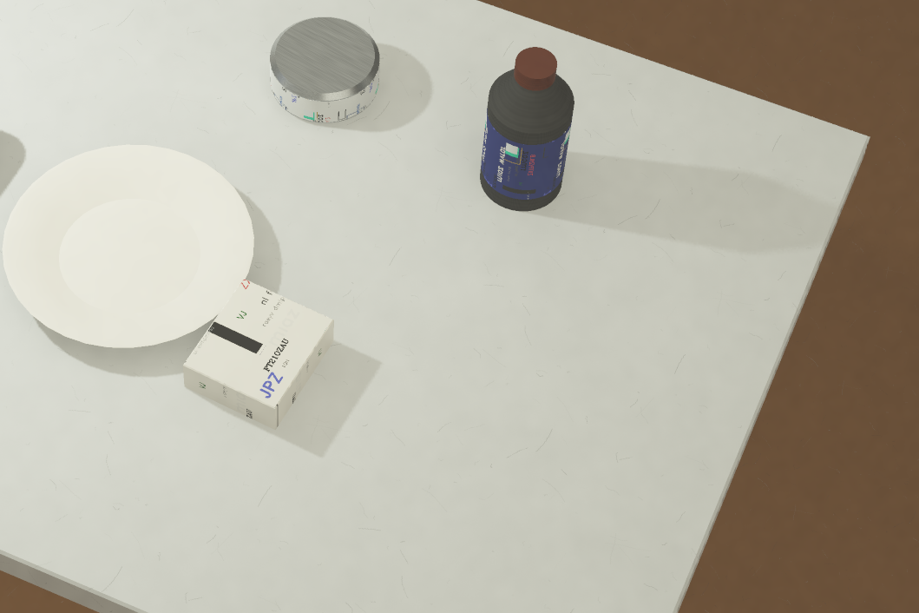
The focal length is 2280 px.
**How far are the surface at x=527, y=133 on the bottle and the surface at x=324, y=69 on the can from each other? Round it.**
around 0.2 metres

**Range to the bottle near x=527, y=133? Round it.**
around 1.6 metres

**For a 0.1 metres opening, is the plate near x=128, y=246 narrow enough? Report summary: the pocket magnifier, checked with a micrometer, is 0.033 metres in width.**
no

